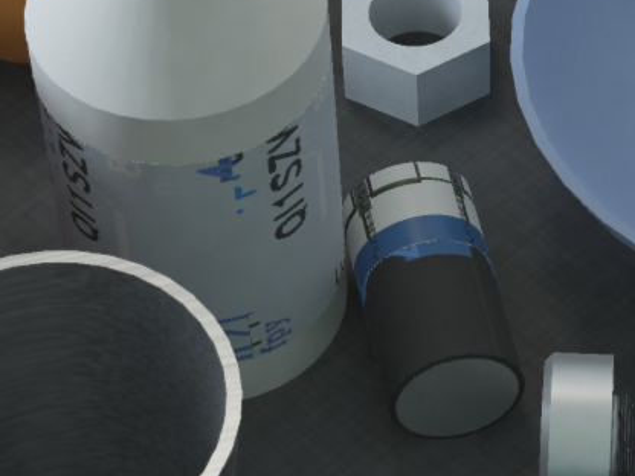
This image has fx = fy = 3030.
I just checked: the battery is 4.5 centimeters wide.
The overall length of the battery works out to 9.5 centimeters.
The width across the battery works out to 4.5 centimeters.
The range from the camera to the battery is 99 centimeters.
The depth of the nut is 112.1 centimeters.
